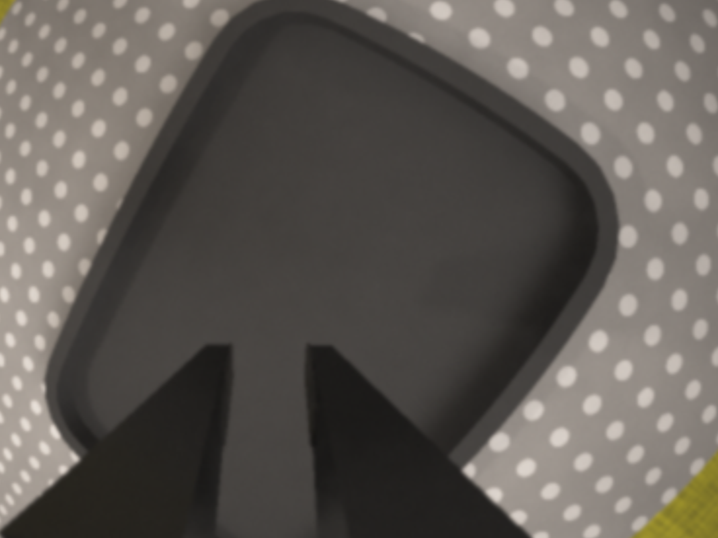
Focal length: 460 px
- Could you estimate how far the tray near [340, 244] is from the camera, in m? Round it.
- about 0.13 m
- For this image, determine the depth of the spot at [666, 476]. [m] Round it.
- about 0.13 m
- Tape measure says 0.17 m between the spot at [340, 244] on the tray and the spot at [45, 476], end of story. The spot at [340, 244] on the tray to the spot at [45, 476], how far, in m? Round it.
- 0.17 m
